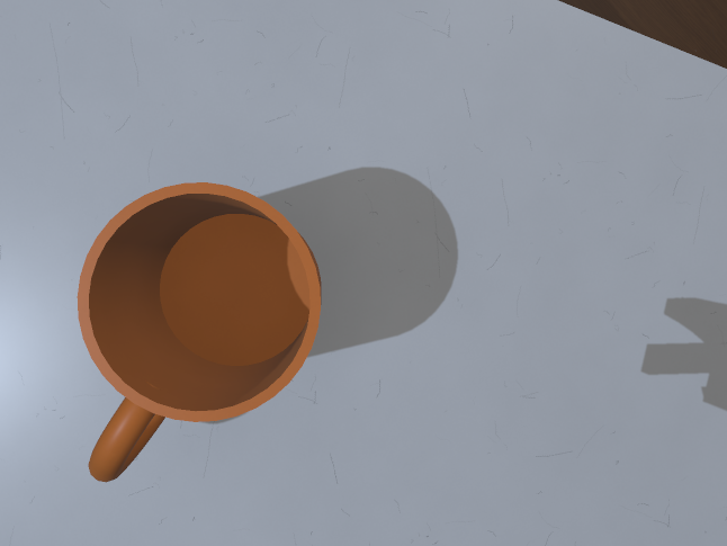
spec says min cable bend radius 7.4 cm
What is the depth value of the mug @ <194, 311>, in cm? About 27.1 cm
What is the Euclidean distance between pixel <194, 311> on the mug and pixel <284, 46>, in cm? About 11.1 cm
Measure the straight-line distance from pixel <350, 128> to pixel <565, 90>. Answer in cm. About 9 cm
